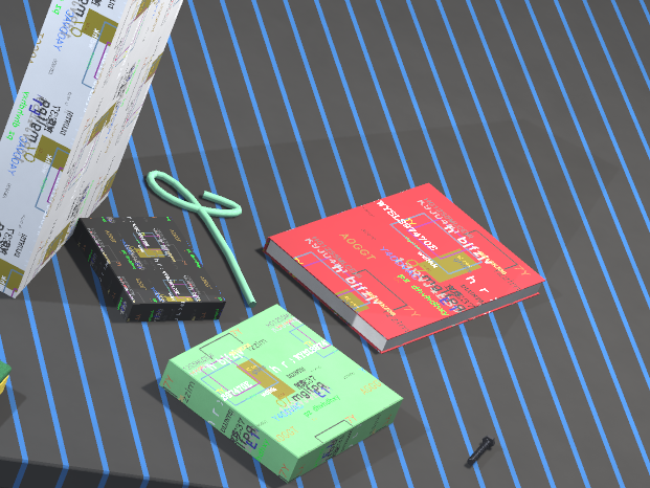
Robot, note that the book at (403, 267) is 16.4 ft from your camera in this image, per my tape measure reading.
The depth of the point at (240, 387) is 15.4 ft.
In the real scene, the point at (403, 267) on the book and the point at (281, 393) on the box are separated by 1.2 ft, point to point.
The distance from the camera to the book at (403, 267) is 16.4 ft.
